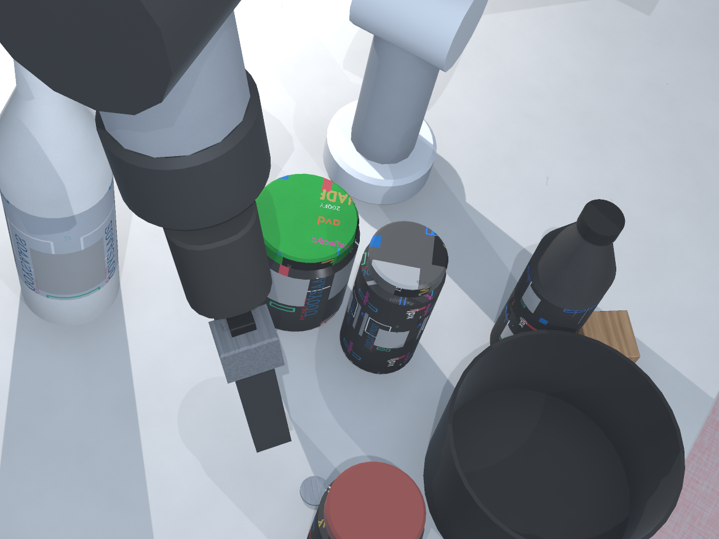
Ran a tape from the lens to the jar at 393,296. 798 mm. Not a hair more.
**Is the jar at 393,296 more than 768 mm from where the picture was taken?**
Yes

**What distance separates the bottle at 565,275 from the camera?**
Roughly 801 mm

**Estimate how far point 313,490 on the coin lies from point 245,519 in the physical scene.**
Roughly 57 mm

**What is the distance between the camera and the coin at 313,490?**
Roughly 841 mm

